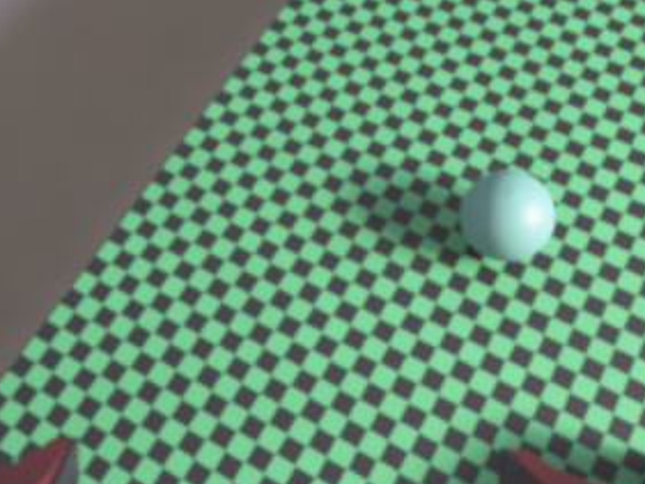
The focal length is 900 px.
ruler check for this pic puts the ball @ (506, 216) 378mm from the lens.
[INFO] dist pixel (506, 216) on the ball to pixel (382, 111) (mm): 100
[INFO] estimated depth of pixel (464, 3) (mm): 482
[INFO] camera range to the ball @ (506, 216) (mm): 378
